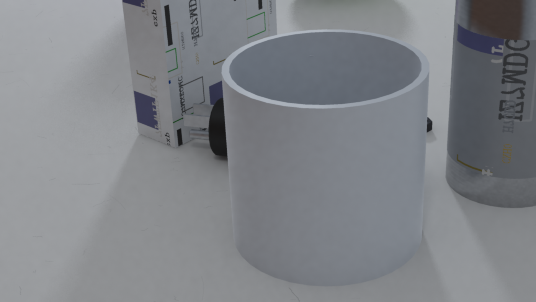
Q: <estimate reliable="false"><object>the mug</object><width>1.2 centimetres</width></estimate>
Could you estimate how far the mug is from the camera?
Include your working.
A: True size ≈ 7.8 cm
Opposite edges: (227, 157), (425, 157)
Size in pixels = 425 - 227 = 198 px
Focal length ≈ 880 px
Distance = focal length · true size / size in pixels = 880 · 7.8 / 198 = 34.7 cm
